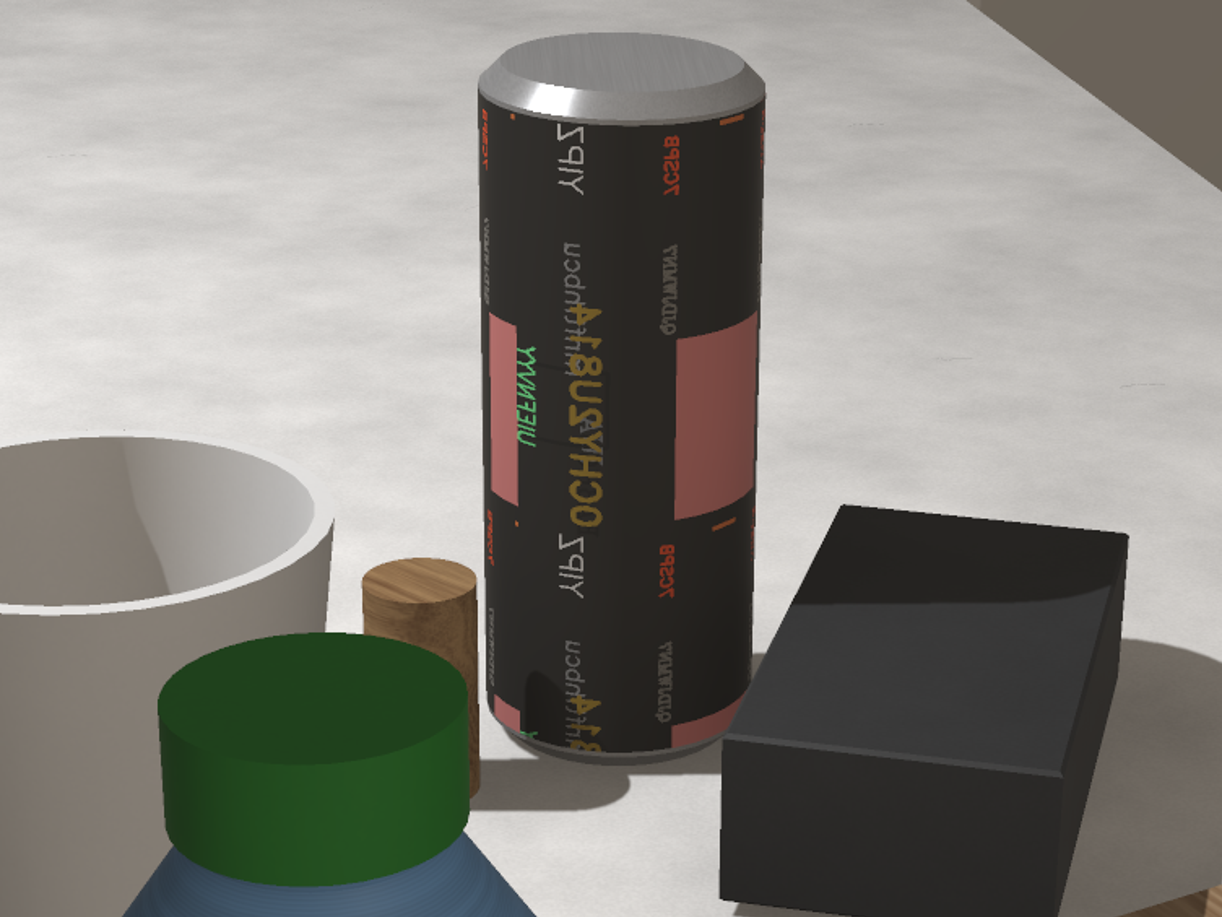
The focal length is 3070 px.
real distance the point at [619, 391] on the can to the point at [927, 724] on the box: 86 mm.
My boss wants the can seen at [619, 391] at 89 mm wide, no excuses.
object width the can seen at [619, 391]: 52 mm.
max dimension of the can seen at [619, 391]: 139 mm.
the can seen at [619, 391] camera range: 564 mm.
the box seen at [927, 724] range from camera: 539 mm.
